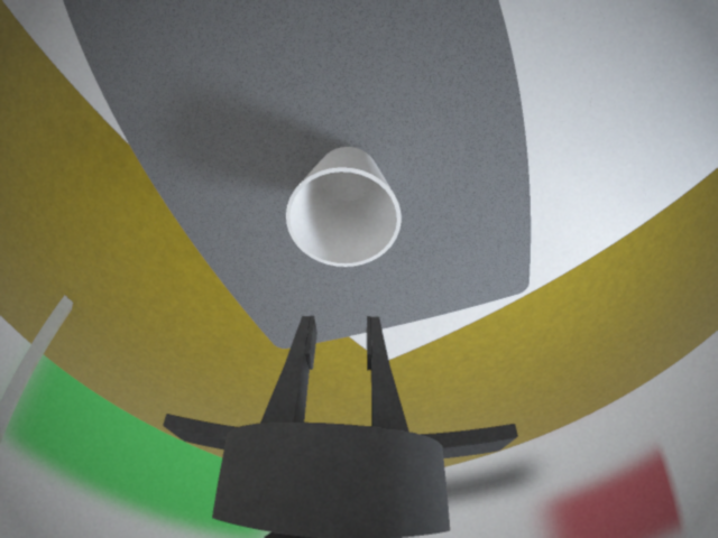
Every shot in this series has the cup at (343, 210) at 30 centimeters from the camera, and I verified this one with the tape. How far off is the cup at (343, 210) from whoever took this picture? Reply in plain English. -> The distance between the lens and the cup at (343, 210) is 30 centimeters.
